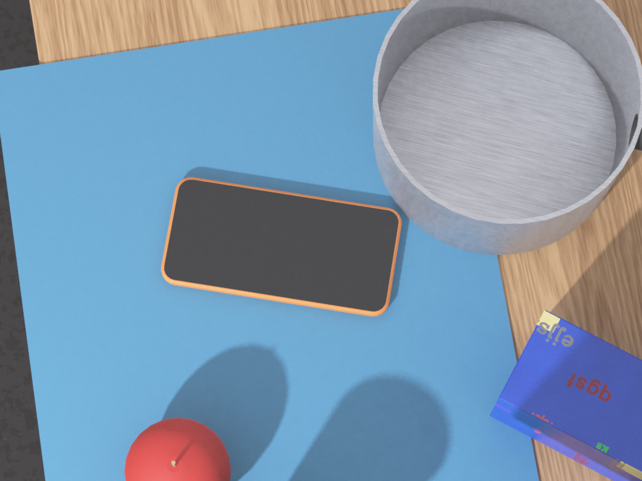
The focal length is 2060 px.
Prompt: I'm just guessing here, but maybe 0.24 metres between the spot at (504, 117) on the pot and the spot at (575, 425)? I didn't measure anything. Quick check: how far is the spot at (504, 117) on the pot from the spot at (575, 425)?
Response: 0.23 metres.

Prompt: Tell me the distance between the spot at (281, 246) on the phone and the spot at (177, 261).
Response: 0.07 metres.

